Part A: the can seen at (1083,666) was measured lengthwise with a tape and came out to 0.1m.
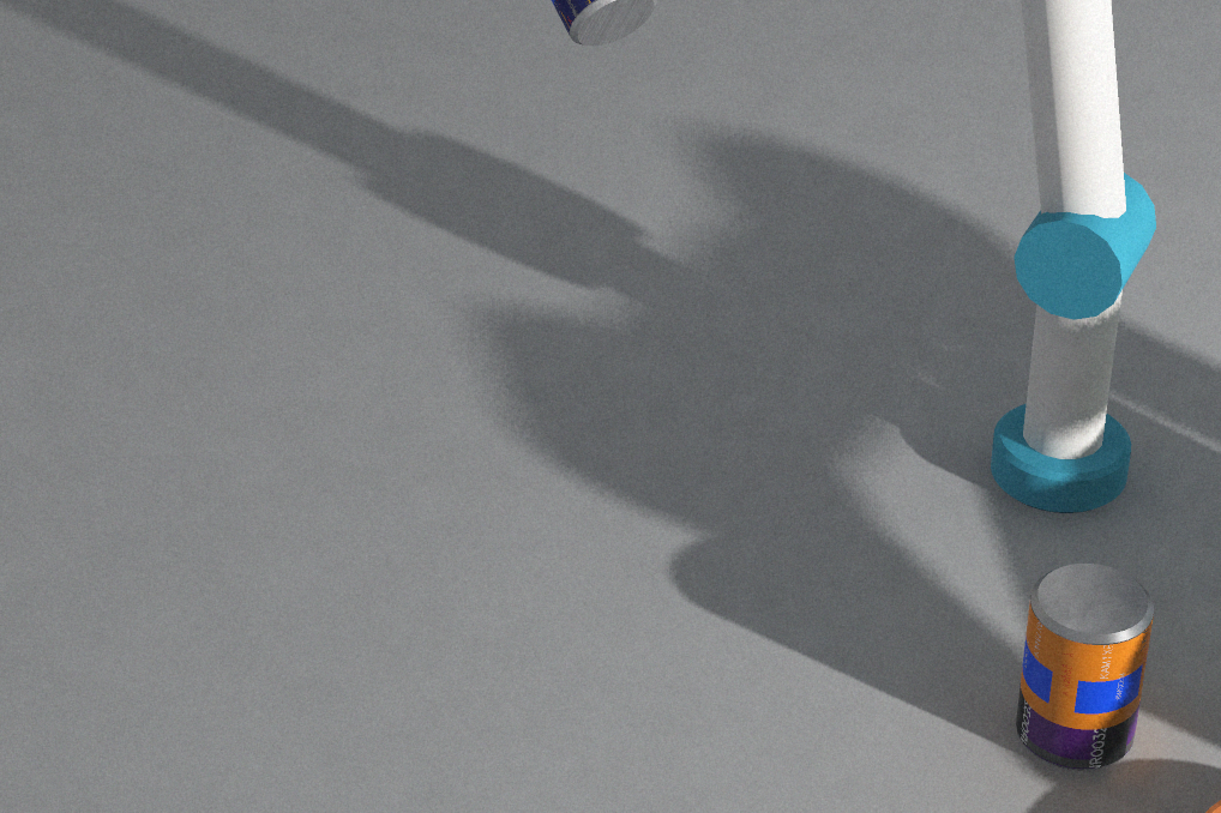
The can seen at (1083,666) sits 1.1m from the camera.
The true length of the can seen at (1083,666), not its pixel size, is 0.1m.
